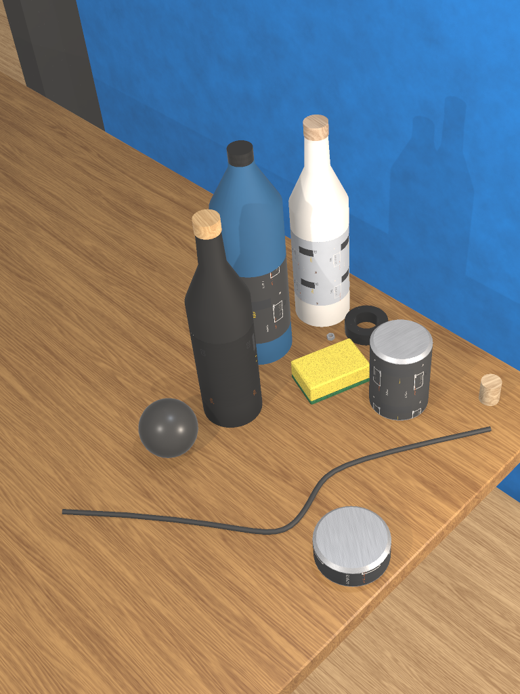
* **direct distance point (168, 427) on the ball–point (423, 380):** 30.9 cm
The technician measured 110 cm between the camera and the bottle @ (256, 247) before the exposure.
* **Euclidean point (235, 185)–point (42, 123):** 77 cm
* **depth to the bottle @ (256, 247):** 110 cm
